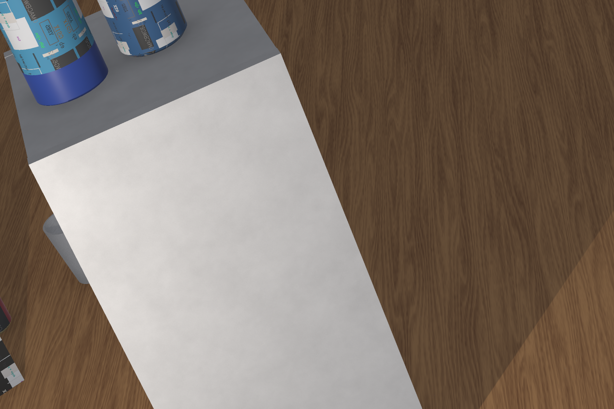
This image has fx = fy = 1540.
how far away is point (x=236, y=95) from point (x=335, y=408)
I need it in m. 0.43
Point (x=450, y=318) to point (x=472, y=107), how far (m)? 0.58
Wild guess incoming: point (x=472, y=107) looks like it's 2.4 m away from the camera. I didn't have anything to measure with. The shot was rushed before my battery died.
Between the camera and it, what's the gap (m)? 2.62
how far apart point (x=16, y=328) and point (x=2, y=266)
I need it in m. 0.23
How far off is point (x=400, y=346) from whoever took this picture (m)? 2.13
